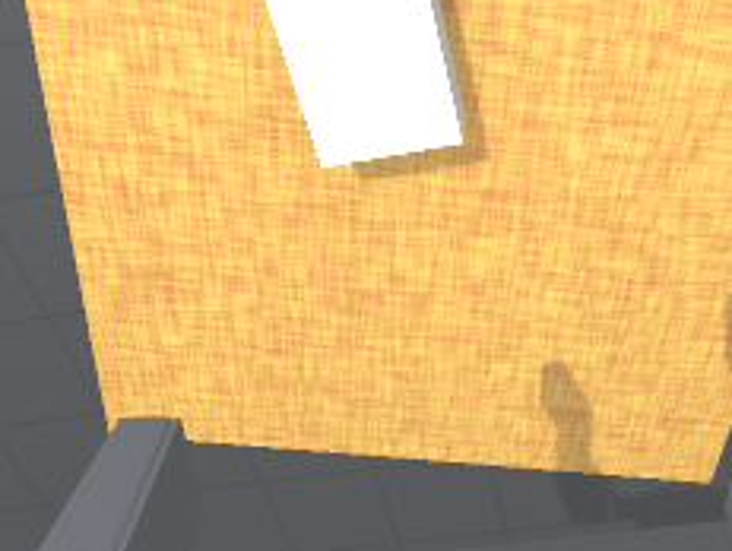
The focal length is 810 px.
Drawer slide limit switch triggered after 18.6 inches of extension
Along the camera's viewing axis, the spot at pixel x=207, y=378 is 15.2 inches out.
